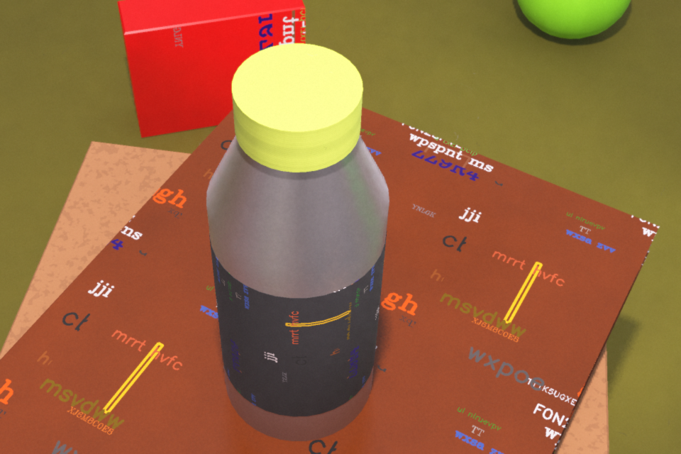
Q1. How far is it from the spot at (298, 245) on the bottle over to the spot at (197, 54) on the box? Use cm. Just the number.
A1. 29.1

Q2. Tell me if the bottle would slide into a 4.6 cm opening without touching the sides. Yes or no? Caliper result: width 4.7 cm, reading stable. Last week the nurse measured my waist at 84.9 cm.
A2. No

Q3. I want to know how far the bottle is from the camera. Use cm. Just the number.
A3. 25.7

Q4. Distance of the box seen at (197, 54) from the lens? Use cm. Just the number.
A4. 53.8

